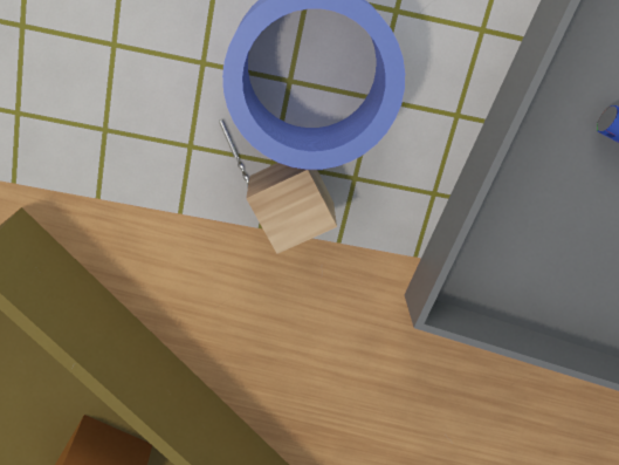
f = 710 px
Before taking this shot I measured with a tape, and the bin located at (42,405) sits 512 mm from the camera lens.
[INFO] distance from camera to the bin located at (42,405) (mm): 512
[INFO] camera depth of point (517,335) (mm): 478
